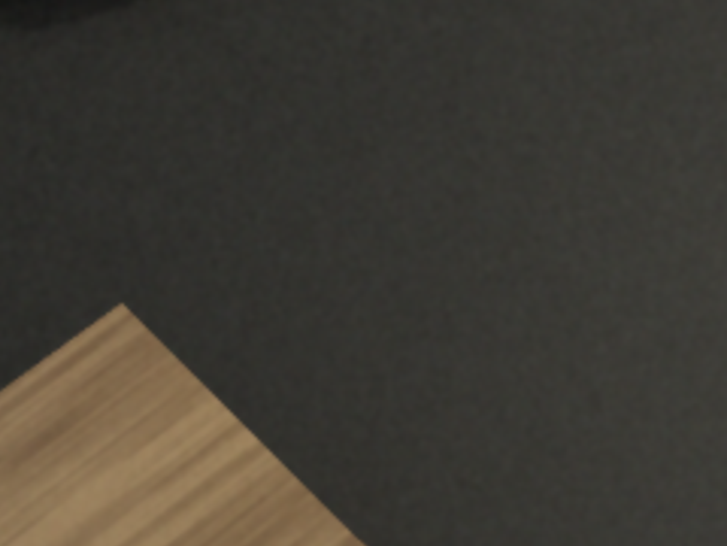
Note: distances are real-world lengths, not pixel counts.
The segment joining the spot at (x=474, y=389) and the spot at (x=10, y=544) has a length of 92 mm.
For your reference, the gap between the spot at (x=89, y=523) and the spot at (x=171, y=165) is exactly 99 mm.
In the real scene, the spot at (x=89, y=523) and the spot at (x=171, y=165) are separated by 99 mm, point to point.
